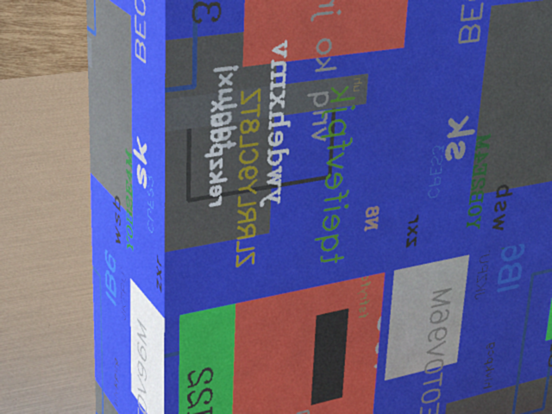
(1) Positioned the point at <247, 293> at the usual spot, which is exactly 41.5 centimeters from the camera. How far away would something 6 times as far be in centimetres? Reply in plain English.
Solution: That comes to 249 cm.
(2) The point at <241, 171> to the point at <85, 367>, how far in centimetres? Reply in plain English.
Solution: Measured in 3D, the distance from the point at <241, 171> to the point at <85, 367> is 42.3 cm.
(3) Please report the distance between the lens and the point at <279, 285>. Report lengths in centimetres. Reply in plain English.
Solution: Relative to the camera, the point at <279, 285> sits at a depth of 42 cm.
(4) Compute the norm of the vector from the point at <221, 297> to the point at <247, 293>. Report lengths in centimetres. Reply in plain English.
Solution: The distance from the point at <221, 297> to the point at <247, 293> is 0.9 cm.
